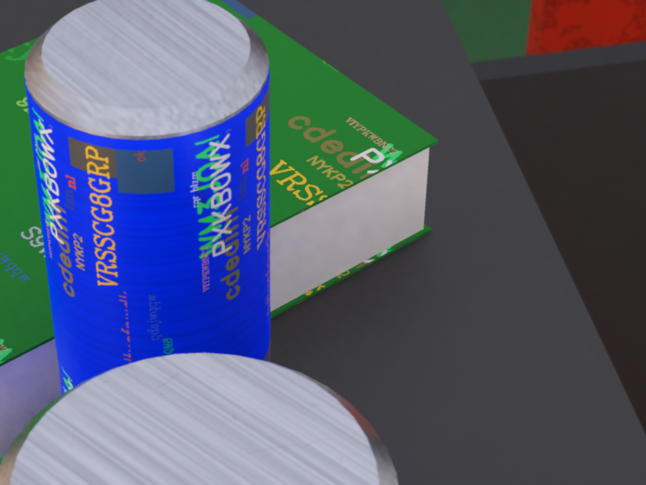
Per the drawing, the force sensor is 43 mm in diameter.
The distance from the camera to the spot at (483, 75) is 1055 mm.
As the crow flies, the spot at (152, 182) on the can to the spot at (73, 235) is 27 mm.
